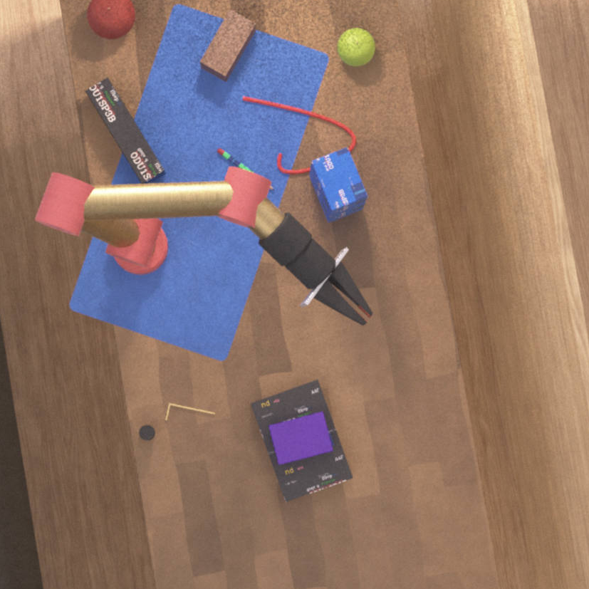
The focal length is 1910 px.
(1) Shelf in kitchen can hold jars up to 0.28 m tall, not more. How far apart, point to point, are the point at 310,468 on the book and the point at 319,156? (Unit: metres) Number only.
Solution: 0.54
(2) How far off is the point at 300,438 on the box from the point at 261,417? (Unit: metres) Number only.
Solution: 0.08
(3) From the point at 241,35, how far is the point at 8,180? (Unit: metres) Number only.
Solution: 0.97
